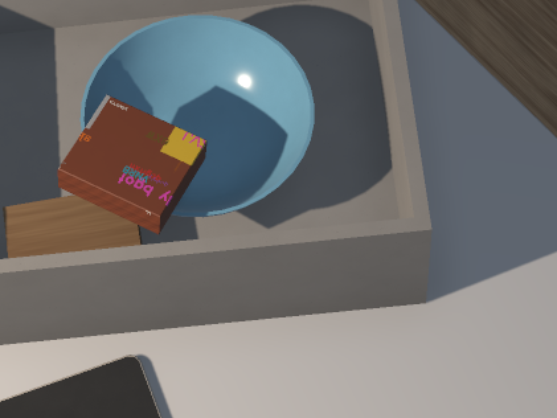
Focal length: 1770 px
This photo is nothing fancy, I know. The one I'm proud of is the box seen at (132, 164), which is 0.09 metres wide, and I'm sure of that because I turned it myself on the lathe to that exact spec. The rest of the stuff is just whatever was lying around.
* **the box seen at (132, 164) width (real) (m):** 0.09
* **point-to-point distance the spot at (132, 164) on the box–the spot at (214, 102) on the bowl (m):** 0.14
